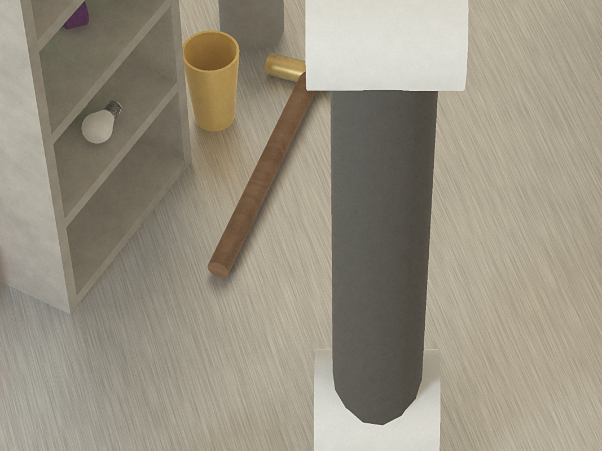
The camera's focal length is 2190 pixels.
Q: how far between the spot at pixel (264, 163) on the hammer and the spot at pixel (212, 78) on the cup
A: 11 cm
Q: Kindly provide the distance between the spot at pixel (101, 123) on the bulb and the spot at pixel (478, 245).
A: 44 cm
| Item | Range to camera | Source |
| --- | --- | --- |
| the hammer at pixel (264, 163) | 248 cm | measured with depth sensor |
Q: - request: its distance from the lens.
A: 248 cm
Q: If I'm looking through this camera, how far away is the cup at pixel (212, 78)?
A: 246 cm
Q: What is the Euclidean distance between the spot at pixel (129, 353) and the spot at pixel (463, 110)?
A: 51 cm
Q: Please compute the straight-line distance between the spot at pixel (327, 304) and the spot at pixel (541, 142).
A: 34 cm
